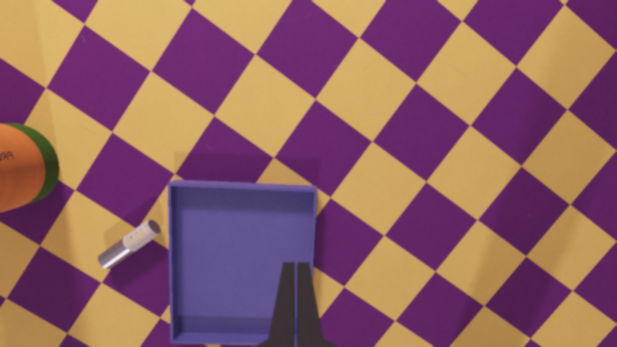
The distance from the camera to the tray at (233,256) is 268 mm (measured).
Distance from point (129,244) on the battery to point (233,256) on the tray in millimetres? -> 80 mm
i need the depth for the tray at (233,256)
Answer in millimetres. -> 268 mm
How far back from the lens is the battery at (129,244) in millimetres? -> 252 mm
